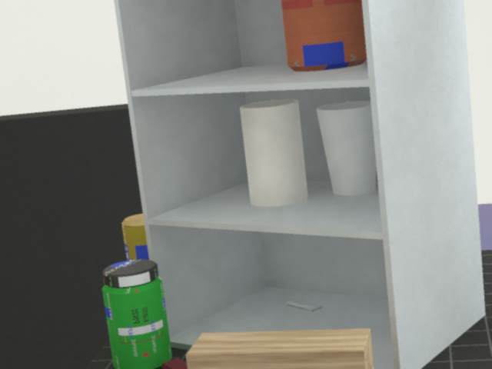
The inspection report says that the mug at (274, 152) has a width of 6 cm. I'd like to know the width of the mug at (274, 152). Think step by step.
Physical size = 6.0 cm (as stated)
Answer: 6.0 cm
